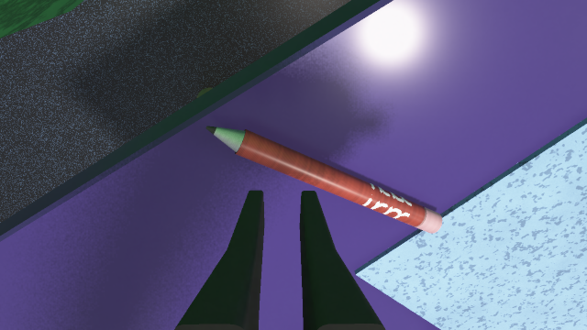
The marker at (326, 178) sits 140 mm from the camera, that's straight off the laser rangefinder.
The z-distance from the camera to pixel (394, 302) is 210 mm.
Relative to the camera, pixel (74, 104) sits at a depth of 963 mm.
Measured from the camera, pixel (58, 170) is 1083 mm away.
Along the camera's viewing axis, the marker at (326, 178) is 140 mm out.
